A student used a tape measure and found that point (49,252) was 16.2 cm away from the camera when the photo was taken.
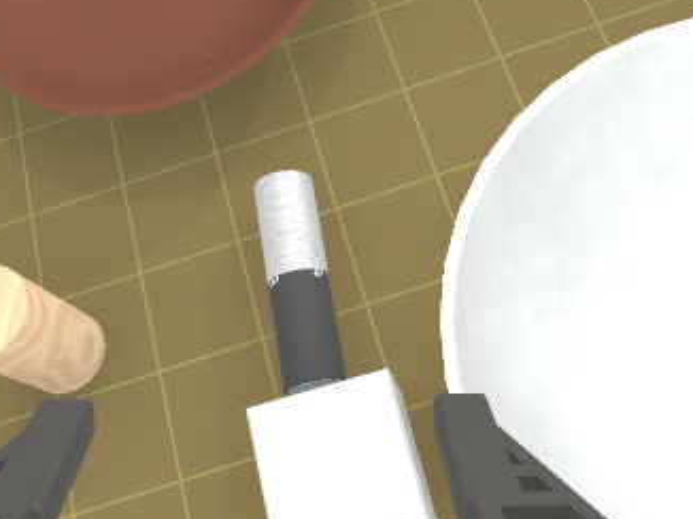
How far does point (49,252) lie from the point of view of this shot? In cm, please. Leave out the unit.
16.2
